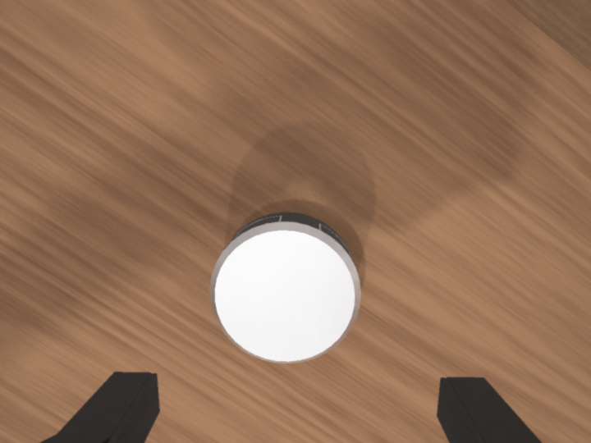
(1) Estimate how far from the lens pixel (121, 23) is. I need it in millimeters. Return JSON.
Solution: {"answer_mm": 227}
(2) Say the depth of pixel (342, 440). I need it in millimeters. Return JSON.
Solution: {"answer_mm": 283}
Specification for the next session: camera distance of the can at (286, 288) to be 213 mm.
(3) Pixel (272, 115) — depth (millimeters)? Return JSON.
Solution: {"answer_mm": 236}
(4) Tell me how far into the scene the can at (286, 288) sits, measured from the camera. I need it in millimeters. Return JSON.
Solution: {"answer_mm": 222}
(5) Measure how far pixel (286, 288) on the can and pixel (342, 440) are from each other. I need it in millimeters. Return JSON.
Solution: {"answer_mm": 137}
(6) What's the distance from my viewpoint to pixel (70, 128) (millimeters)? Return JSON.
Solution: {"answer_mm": 241}
